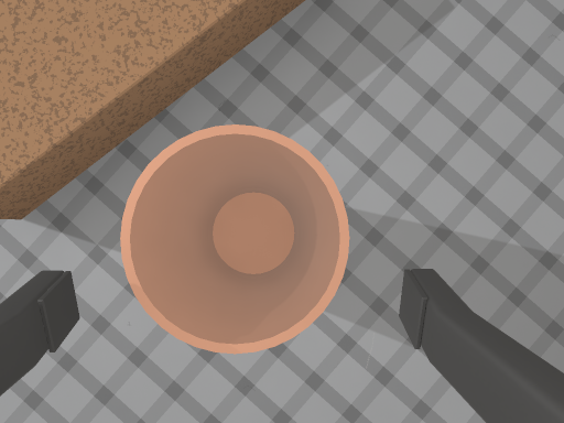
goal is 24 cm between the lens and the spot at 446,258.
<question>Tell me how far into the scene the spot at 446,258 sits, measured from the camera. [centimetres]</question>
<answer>I'd estimate 23.1 cm.</answer>
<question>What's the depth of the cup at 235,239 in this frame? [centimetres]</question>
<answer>22.6 cm from the camera.</answer>
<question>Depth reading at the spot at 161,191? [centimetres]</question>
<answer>Close to 14.5 cm.</answer>
